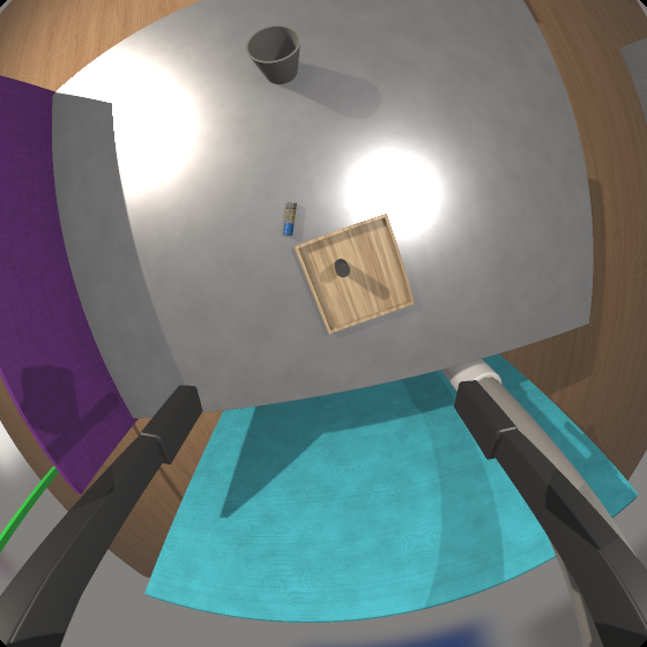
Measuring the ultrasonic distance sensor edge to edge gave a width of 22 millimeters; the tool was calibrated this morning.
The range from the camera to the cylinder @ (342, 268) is 378 millimeters.
